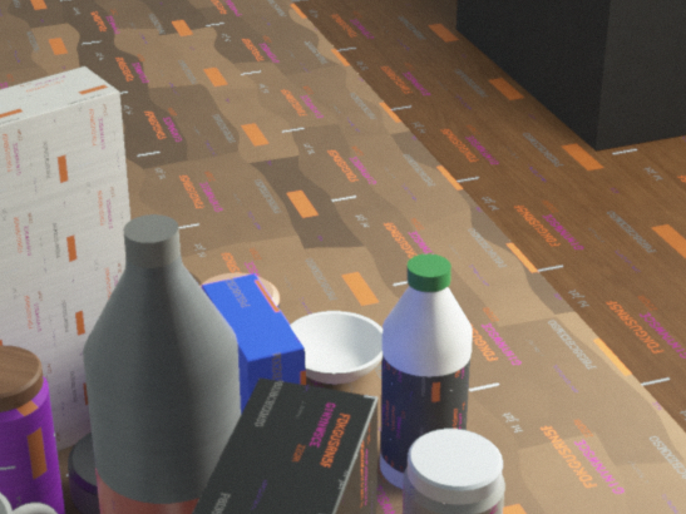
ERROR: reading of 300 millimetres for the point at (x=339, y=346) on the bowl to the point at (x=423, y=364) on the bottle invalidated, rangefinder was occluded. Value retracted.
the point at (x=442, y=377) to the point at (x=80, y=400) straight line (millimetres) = 281
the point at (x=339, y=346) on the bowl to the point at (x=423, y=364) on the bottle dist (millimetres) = 215
